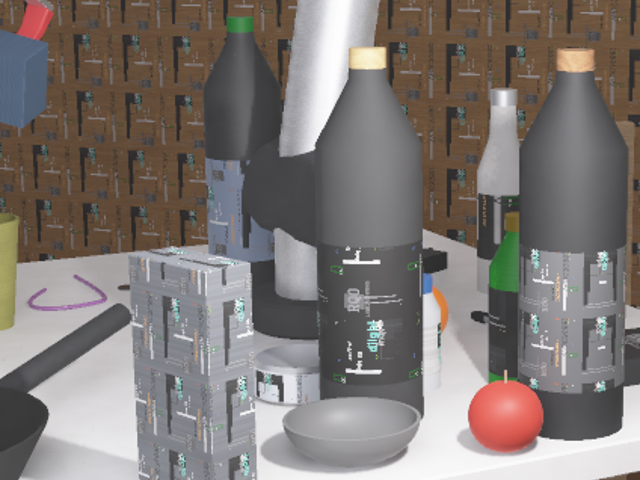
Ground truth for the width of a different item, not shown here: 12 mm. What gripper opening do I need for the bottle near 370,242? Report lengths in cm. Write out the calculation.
Distance: about 120.7 cm
Opposite edges: (318, 233), (422, 232)
Size in pixels = sqrt((422 - 318)^2 + (233 - 232)^2) = 104 px
Focal length: about 1480 px
Physical size = distance * size in pixels / focal length = 120.7 * 104 / 1480 = 8.5 cm
